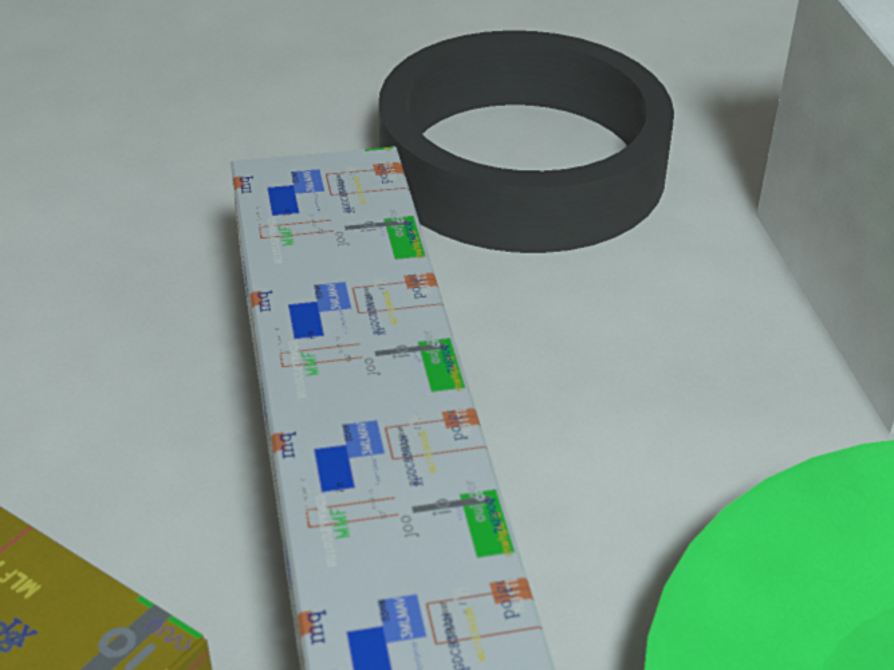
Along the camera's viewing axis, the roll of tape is 16 in out.
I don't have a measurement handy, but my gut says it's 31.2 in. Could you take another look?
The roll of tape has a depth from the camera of 16 in.
